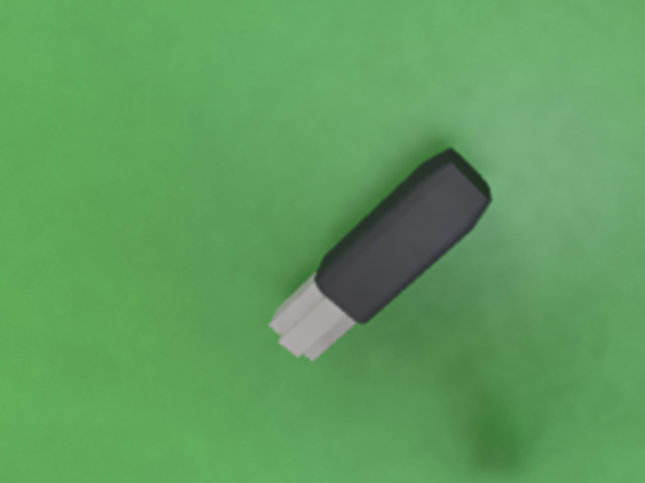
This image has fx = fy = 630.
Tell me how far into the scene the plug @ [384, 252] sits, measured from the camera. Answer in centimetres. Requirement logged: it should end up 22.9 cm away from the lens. 11.4
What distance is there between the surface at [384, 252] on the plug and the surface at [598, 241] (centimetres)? 4.5
